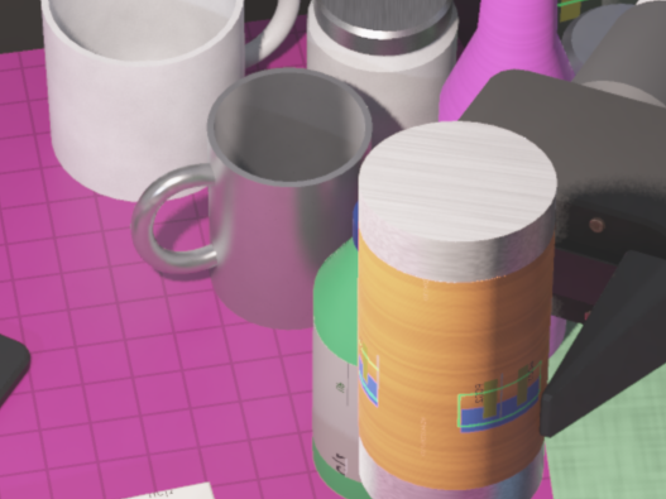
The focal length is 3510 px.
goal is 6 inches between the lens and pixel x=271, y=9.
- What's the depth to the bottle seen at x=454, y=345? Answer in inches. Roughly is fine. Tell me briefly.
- Relative to the camera, the bottle seen at x=454, y=345 sits at a depth of 40 inches.
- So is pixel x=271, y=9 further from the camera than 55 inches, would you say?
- Yep.
